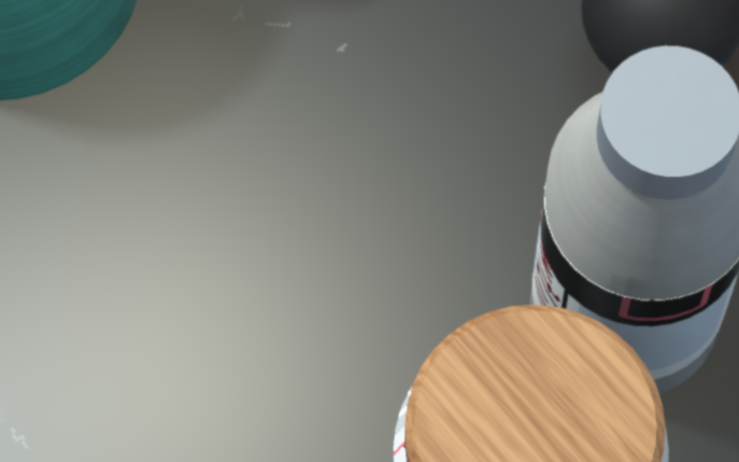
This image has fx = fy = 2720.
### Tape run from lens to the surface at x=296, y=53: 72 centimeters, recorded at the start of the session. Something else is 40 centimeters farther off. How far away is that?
112 centimeters

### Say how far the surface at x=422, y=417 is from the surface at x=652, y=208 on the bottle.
7 centimeters

